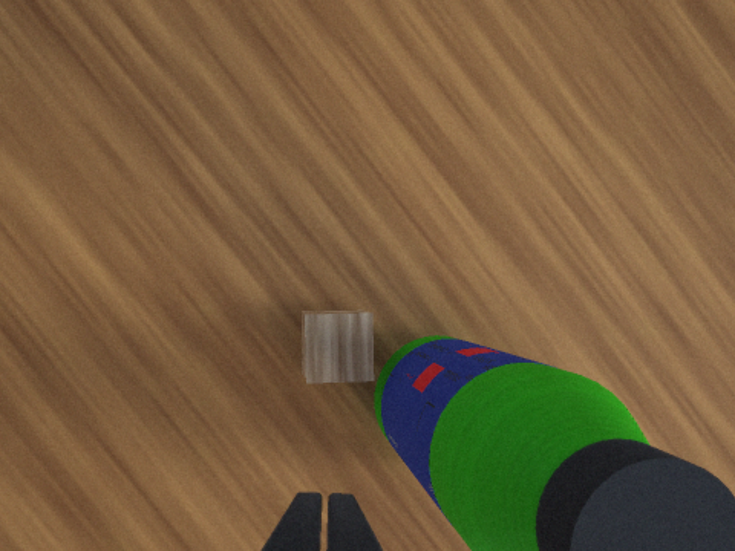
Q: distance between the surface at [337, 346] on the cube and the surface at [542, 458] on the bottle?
0.099m

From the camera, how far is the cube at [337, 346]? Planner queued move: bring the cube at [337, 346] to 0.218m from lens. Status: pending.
0.211m

